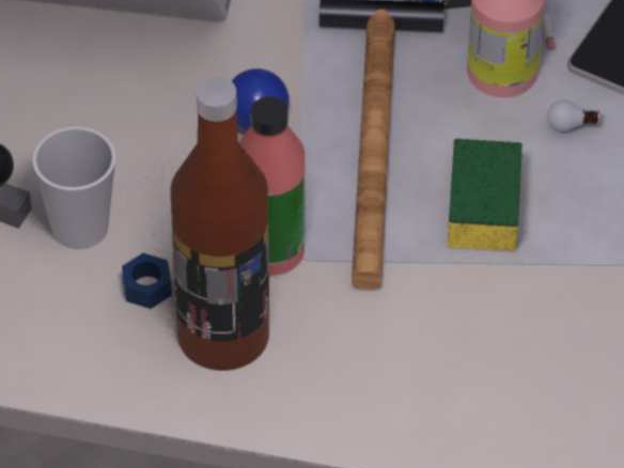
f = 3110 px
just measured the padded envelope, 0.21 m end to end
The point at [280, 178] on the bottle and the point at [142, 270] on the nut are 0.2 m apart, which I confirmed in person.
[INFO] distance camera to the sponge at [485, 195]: 3.17 m.
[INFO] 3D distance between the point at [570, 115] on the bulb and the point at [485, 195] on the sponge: 0.16 m.
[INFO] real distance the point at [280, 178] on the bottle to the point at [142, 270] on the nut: 0.2 m.
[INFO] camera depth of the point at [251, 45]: 3.37 m.
